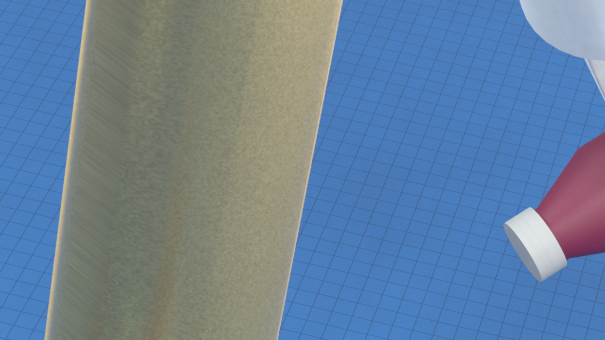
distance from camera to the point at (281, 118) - 64 centimetres
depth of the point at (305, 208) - 136 centimetres
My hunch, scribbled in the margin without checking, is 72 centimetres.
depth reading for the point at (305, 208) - 136 centimetres
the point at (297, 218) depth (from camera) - 67 centimetres
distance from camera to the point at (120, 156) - 64 centimetres
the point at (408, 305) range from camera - 130 centimetres
